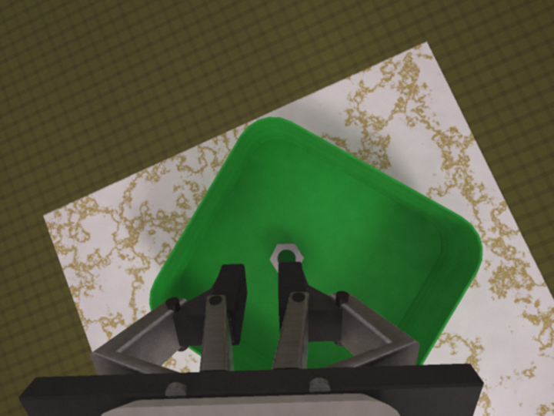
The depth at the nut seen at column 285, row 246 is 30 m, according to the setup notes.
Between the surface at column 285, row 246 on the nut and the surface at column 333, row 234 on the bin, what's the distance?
Approx. 5.7 cm
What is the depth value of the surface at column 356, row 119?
Approx. 31.9 cm
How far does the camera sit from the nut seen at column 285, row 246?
About 30 cm, going by the photo. Is 30 m a typo?
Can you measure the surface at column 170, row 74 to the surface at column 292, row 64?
Approx. 51.4 cm
